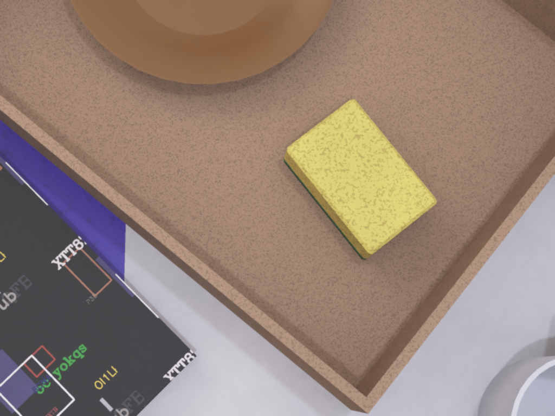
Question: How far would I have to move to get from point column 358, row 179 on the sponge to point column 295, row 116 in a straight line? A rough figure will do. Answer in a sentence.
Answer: That's roughly 0.07m.

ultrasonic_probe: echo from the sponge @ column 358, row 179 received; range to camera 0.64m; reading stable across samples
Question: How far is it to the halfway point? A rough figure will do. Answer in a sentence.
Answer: Going by the figure you gave, it's 0.32m.

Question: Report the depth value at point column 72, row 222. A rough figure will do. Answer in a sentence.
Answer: The depth is 0.66m.

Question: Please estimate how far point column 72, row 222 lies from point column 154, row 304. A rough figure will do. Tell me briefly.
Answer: Straight line: 0.08m.

